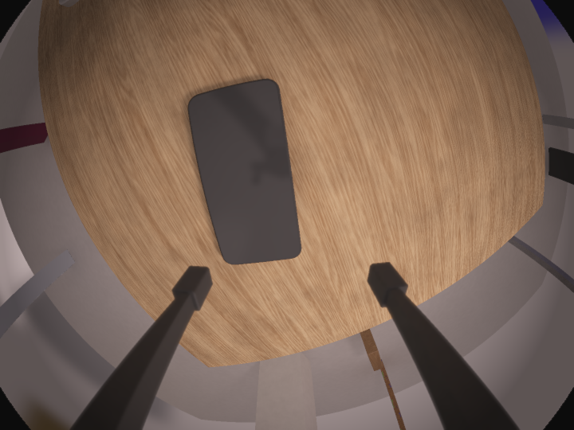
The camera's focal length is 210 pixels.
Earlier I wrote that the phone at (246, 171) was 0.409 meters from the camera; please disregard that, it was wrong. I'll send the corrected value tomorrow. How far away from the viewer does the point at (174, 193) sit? 0.172 meters
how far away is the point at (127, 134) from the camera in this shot 0.149 meters
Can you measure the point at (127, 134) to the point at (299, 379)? 1.923 meters
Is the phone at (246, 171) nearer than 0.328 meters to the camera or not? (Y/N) Y
